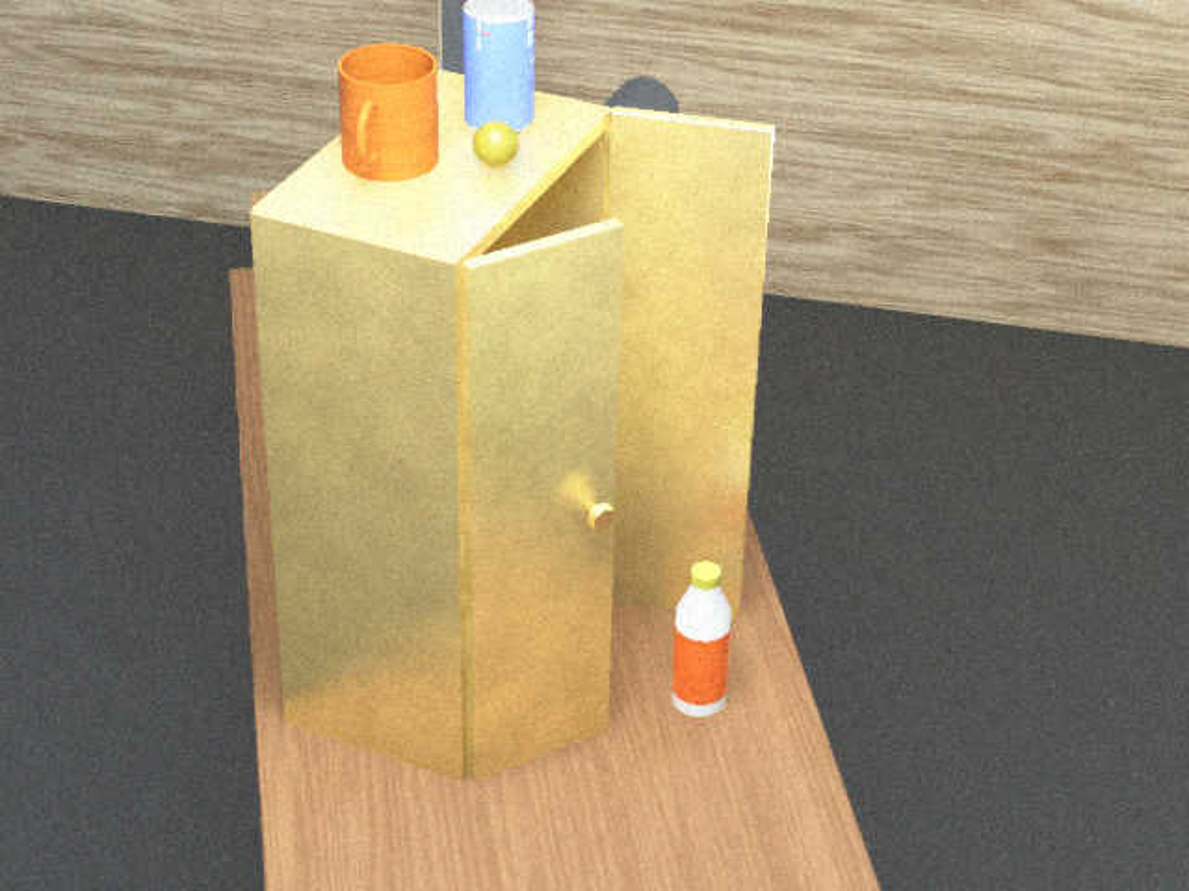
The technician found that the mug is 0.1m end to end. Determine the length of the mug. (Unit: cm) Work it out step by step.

Actual size = 10.0 cm (from the question)
No estimate is needed, so the answer is 10.0 cm.
